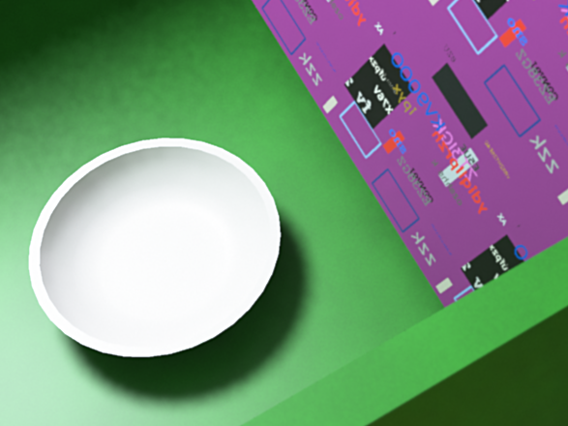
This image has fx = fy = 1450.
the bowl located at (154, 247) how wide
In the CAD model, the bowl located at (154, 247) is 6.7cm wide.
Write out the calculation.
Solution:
Real size ≈ 6.7 cm (your figure)
There's nothing to calculate: the width is 6.7 cm.
